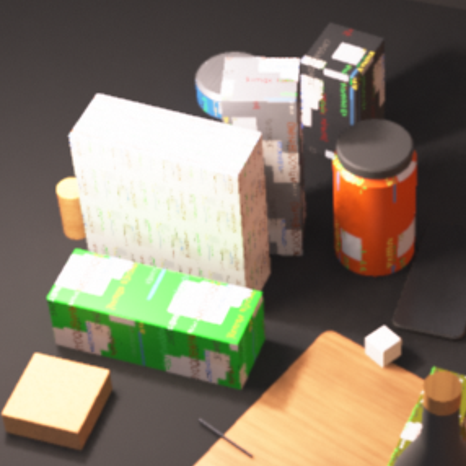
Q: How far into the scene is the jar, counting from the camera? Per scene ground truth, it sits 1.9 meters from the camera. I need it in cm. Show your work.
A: Distance from the camera ≈ 190.0 cm (from the question)
Answer: 190.0 cm
